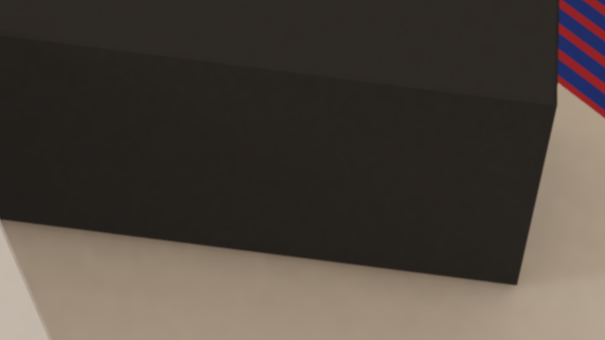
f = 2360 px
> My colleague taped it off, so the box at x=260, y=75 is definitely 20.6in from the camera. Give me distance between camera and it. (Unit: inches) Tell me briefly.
That's 20.6in.
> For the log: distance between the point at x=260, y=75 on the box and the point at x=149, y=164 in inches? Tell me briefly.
I get 1.6in.
